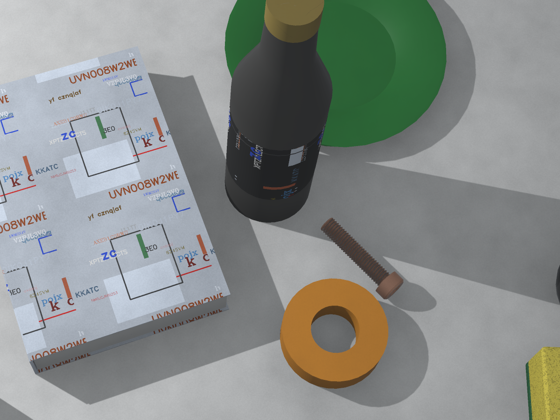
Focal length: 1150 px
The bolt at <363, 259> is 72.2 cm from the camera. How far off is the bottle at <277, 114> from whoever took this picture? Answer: Roughly 61.2 cm.
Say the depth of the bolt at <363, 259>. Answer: 72.2 cm.
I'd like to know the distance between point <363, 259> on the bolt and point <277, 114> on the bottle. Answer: Roughly 14.7 cm.
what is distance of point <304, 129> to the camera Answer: Roughly 62.5 cm.
